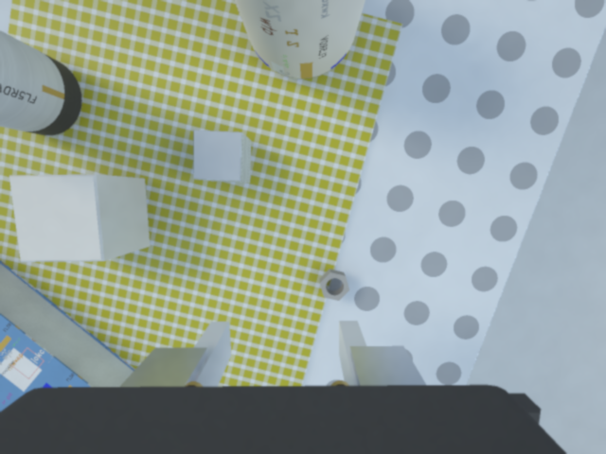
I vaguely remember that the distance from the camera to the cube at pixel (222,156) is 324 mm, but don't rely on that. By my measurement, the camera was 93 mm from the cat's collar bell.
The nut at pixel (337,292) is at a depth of 211 mm.
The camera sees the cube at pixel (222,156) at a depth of 177 mm.
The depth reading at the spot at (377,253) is 214 mm.
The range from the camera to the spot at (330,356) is 225 mm.
